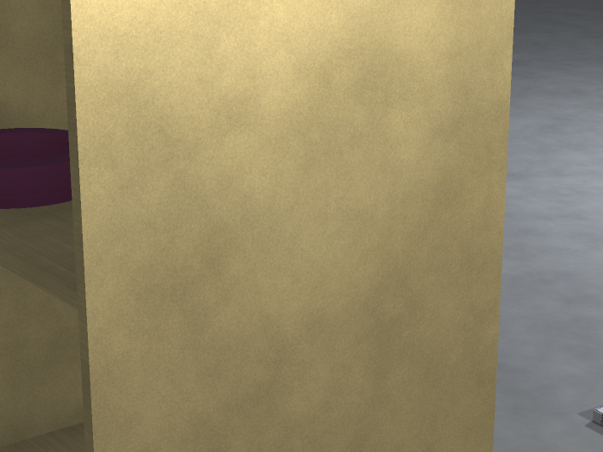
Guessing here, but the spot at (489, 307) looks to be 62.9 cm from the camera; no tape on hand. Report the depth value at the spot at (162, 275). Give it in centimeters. Roughly 68 cm
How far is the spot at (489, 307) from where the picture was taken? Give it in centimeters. Roughly 83.6 cm
